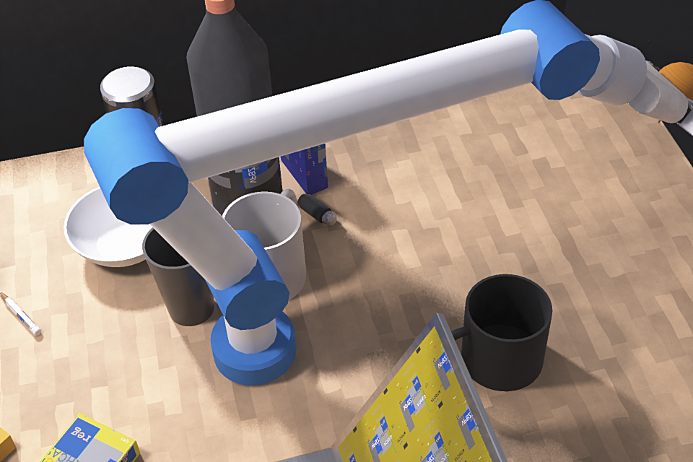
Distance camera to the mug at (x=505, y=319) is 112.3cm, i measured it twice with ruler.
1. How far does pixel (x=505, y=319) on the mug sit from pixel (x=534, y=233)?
roughly 14.4cm
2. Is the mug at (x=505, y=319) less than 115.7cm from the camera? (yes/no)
yes
